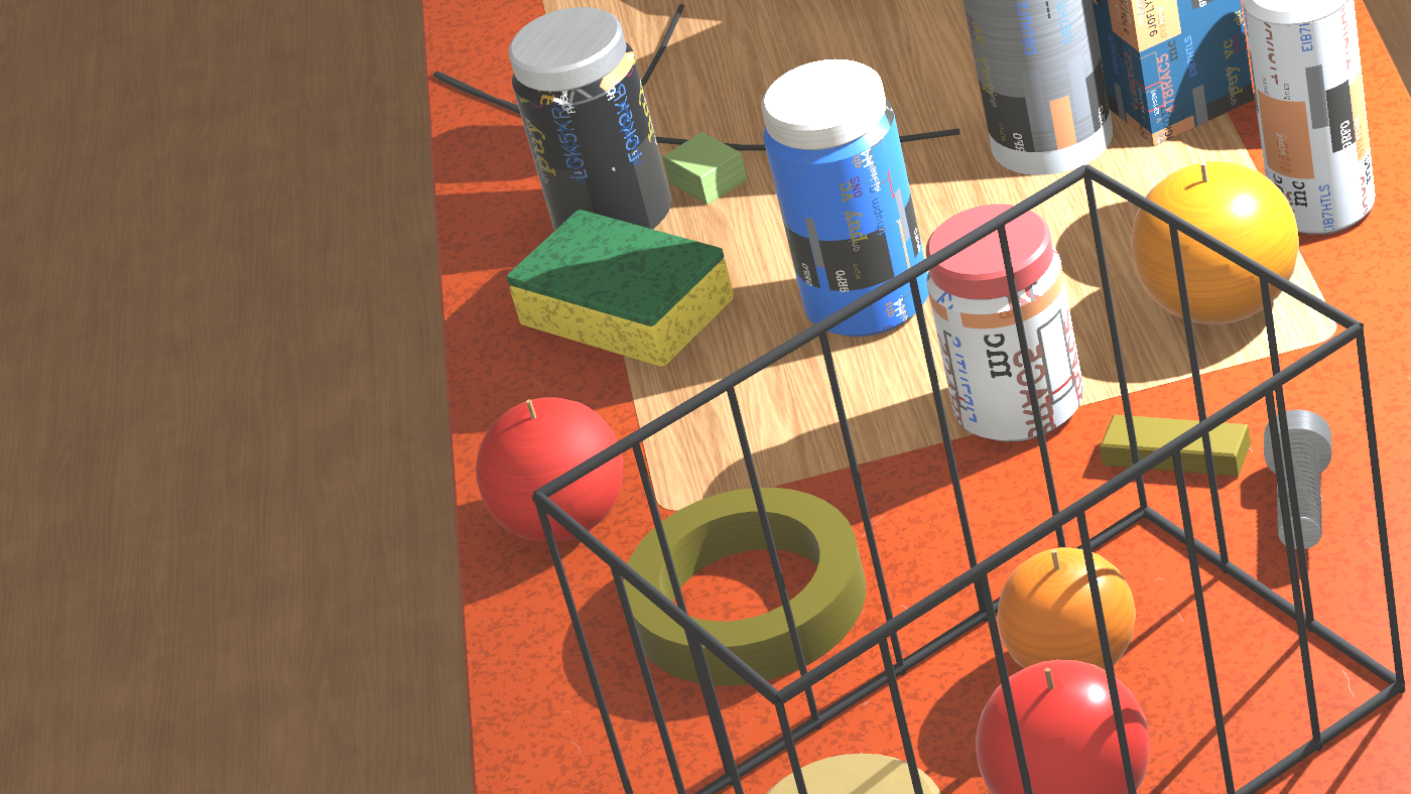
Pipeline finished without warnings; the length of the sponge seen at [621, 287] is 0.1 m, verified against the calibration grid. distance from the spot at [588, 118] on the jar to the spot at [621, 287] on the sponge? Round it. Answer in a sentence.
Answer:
From the spot at [588, 118] on the jar to the spot at [621, 287] on the sponge it is 0.1 m.
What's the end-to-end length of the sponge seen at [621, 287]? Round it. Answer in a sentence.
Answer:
Along its longest axis, the sponge seen at [621, 287] measures 0.1 m.
